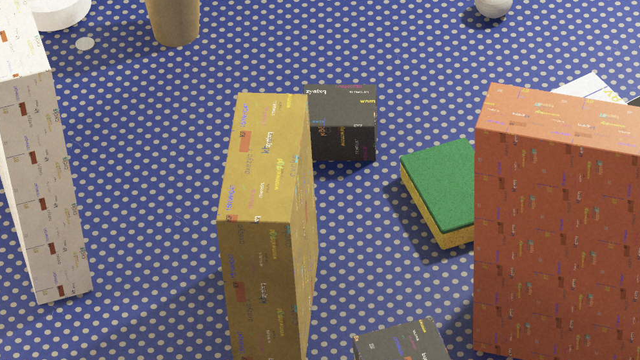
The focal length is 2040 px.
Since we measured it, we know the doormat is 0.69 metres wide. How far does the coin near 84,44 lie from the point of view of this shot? About 2.2 metres.
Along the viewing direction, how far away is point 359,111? About 2.03 metres.
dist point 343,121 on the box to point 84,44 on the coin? About 0.34 metres.
